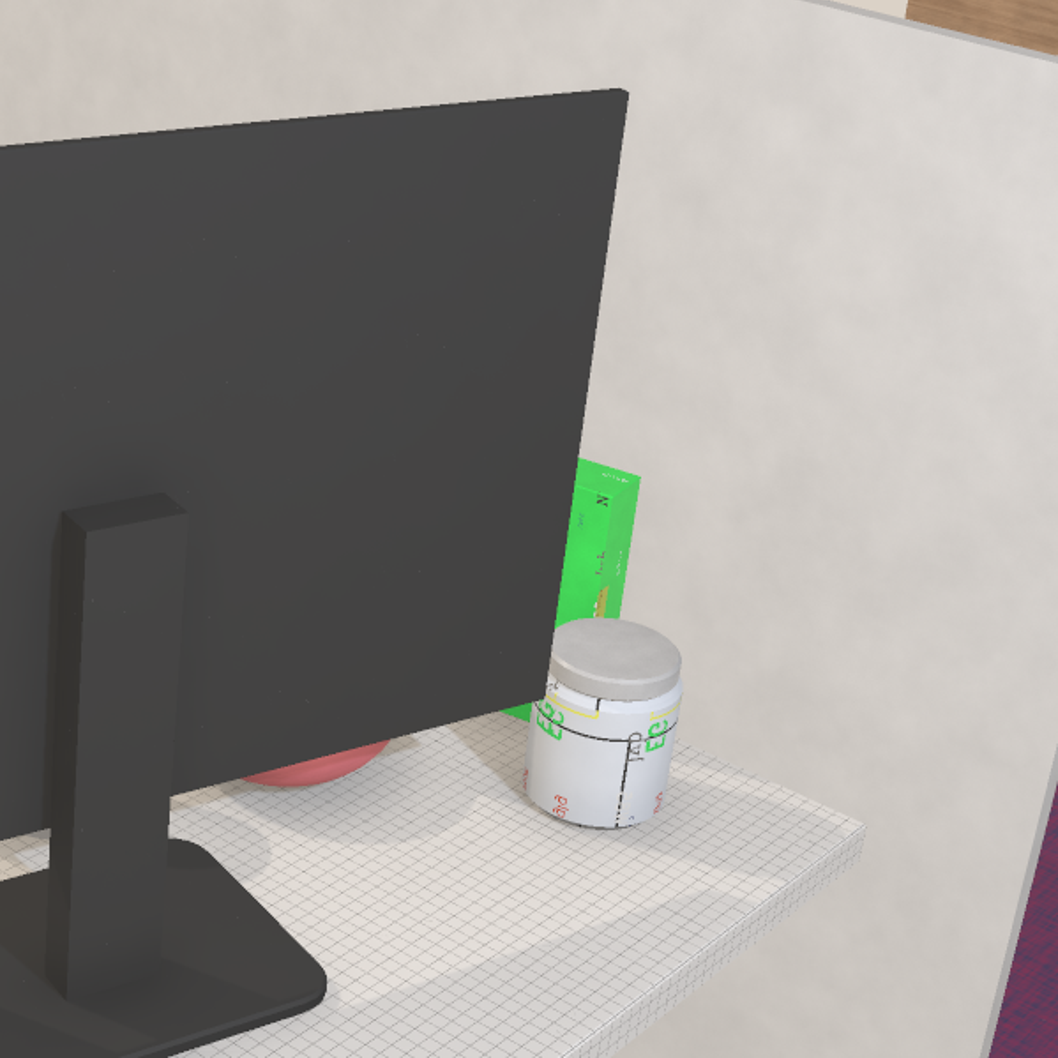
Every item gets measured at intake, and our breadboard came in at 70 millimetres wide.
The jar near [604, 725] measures 85 millimetres across.
